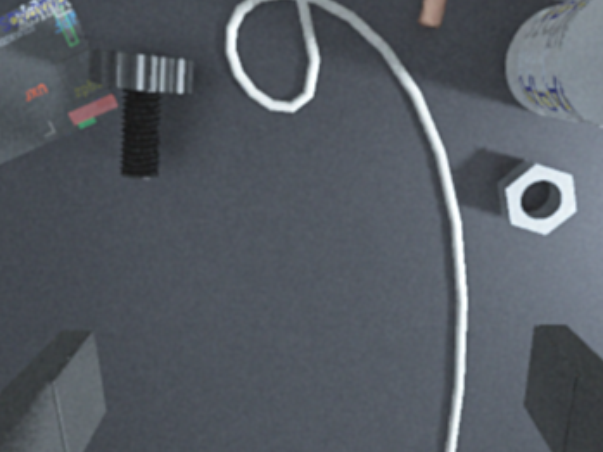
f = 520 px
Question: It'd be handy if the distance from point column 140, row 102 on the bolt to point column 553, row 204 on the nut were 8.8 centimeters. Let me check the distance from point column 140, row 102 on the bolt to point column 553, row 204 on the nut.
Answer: About 17.2 centimeters

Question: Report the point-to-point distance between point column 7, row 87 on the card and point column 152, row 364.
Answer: About 14.4 centimeters

